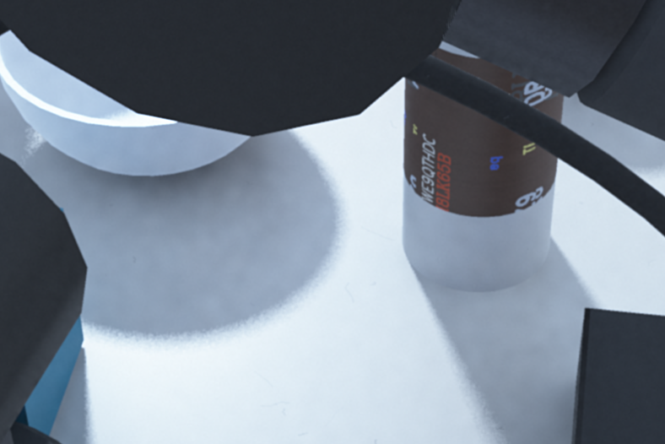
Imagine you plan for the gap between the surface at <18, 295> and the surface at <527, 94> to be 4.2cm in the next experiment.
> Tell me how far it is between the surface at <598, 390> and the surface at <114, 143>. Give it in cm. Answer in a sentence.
The Euclidean distance from the surface at <598, 390> to the surface at <114, 143> measures 22.1cm.
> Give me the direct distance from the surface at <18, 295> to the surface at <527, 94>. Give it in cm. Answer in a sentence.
In the real scene, the surface at <18, 295> and the surface at <527, 94> are separated by 22.1cm, point to point.
